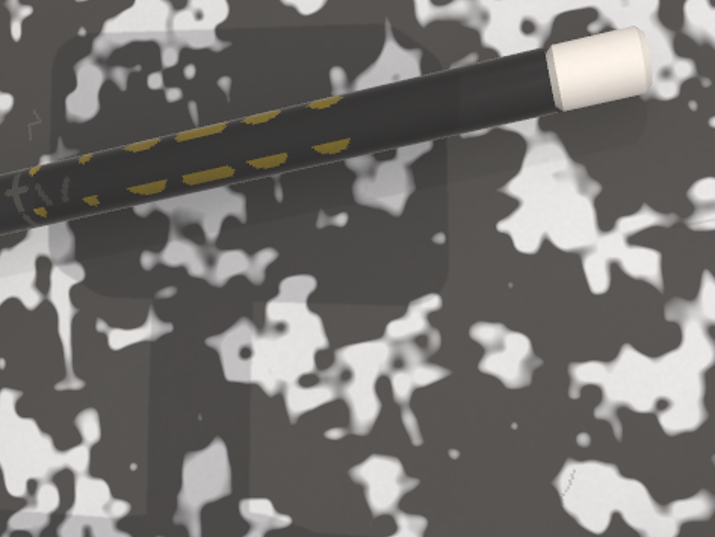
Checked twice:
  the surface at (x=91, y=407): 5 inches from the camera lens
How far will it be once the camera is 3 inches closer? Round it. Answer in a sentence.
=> It works out to 2 inches.
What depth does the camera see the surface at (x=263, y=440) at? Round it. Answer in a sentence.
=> The depth is 5 inches.
